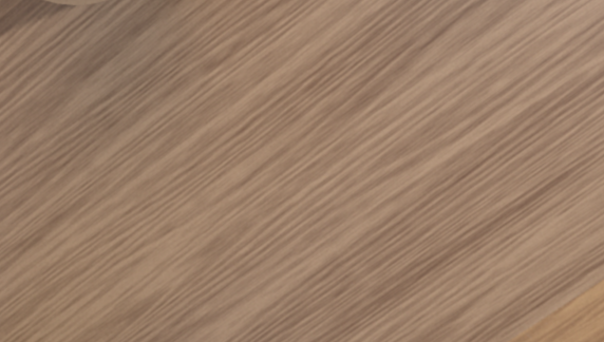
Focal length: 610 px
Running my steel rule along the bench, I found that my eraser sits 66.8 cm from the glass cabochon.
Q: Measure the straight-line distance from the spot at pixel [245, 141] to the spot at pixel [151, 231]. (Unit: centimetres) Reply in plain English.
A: About 7.6 cm, straight-line.
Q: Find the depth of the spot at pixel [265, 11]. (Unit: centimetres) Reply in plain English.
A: Roughly 30.9 cm.
